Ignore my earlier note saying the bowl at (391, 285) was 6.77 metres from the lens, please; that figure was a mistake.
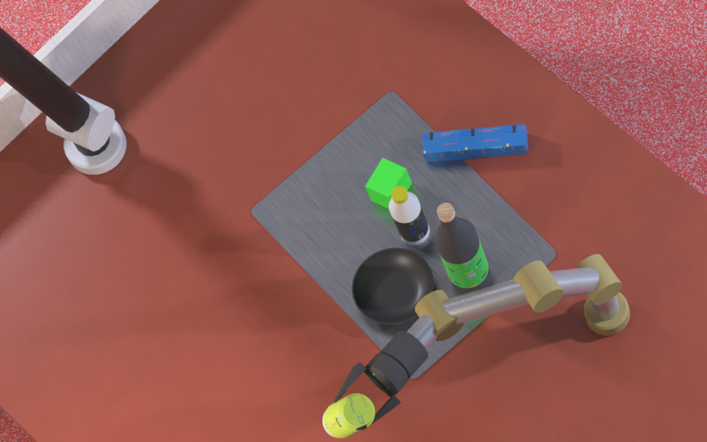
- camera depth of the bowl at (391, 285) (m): 5.63
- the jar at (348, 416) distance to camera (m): 5.2
